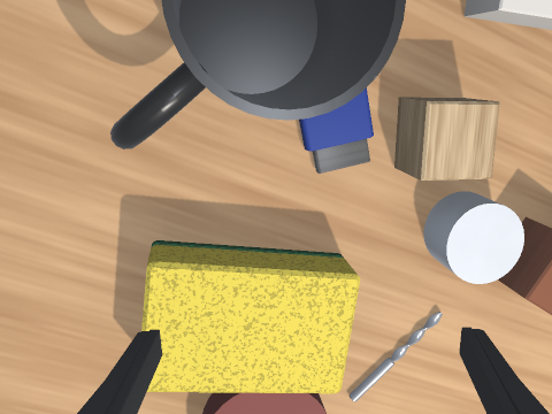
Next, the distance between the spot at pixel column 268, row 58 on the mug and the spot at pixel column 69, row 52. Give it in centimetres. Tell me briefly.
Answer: About 8.6 centimetres, straight-line.
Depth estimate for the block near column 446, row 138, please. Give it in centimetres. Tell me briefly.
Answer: Its depth is about 23.3 centimetres.
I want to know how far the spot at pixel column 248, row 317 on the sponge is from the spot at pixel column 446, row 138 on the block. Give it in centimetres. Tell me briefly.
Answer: My estimate is 12 centimetres.
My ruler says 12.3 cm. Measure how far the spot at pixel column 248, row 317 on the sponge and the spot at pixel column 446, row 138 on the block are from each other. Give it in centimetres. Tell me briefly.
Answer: The stated value is 12.3 centimetres.
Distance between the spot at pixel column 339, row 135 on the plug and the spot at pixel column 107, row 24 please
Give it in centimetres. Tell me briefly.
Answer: Straight line: 11.7 centimetres.
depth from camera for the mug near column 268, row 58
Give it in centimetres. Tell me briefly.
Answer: Depth: 25 centimetres.
